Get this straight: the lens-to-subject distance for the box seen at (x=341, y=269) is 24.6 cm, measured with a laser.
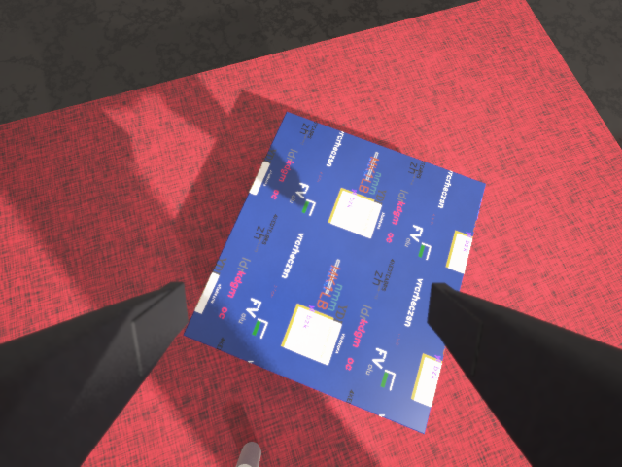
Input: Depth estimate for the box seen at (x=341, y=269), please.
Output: That's 24.6 cm.
